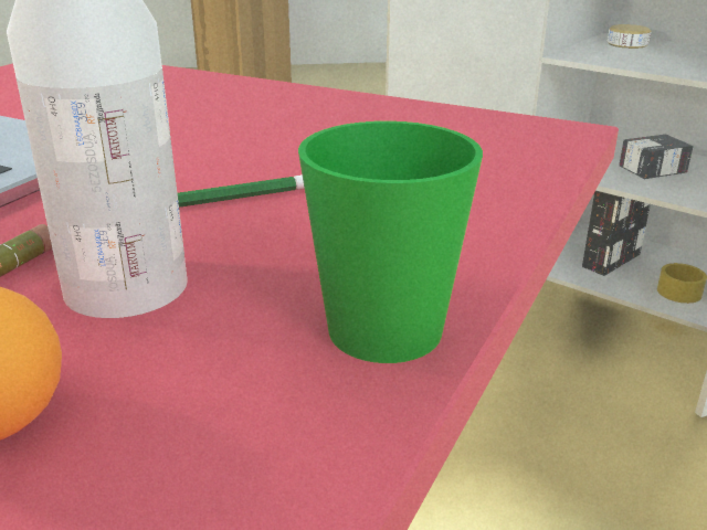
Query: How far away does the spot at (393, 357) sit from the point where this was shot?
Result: Around 32.7 cm
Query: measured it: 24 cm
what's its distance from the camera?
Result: 24 cm
